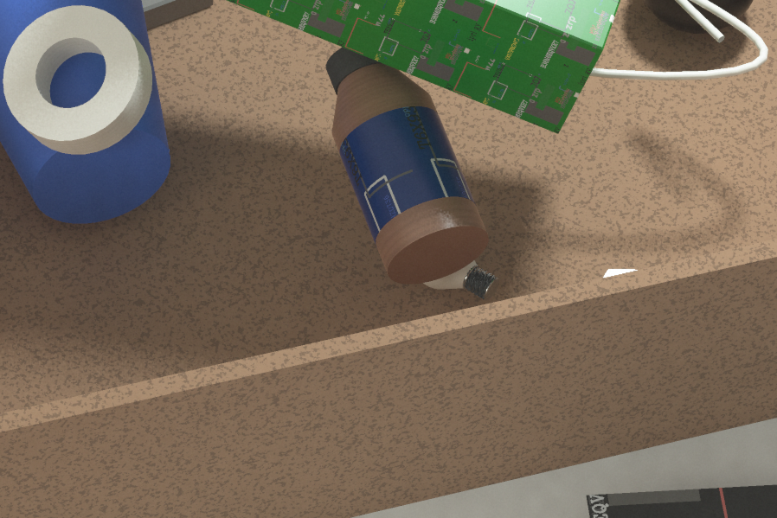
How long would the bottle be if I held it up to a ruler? 0.11m
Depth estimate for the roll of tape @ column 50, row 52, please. 1.77m
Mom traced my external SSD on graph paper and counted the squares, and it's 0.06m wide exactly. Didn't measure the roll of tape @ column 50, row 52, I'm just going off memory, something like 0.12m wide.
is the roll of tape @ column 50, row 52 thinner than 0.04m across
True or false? false
